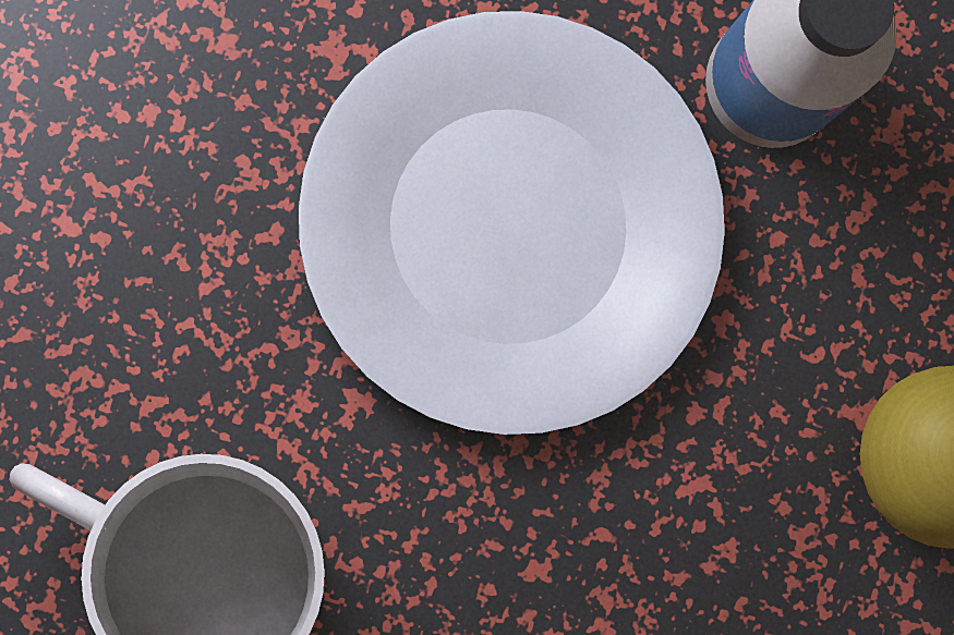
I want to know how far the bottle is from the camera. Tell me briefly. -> Looks like 91.4 cm.
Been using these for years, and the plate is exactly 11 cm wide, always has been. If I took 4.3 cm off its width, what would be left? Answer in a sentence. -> That would be 6.7 cm.
